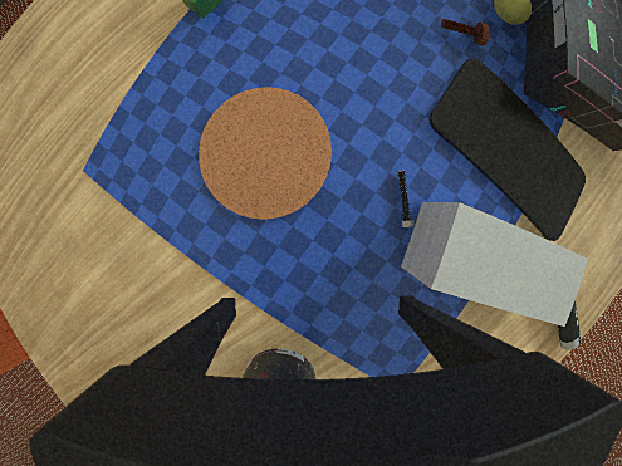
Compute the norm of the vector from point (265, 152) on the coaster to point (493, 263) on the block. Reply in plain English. The distance is about 15.7 cm.
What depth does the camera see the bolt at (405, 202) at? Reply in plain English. Roughly 20.8 cm from the viewpoint.
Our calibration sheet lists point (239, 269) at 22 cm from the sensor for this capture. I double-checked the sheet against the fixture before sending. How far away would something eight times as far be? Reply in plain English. That comes to 176 cm.
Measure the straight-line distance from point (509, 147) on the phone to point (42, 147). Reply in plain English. I get 39.1 cm.
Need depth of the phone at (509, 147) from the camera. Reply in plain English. Depth: 20.4 cm.
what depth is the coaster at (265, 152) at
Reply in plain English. Depth: 20.8 cm.
